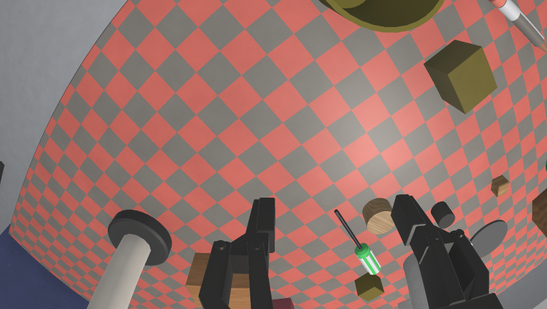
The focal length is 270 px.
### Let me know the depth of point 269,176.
28 cm

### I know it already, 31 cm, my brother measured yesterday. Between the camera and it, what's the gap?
31 cm

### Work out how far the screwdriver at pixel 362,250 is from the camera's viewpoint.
34 cm

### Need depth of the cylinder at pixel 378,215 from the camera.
30 cm

